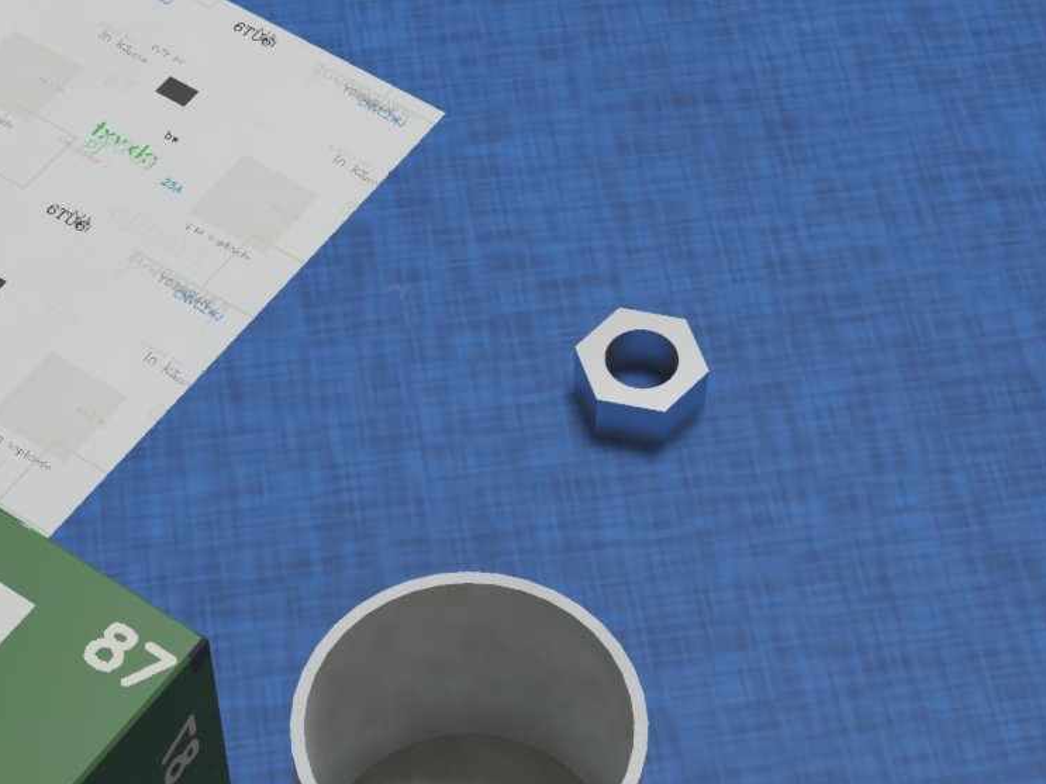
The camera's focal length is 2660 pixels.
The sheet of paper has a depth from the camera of 0.78 m.
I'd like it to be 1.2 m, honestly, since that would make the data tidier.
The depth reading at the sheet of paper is 0.78 m.
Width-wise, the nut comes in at 0.04 m.
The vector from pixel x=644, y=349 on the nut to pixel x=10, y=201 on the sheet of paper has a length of 0.19 m.
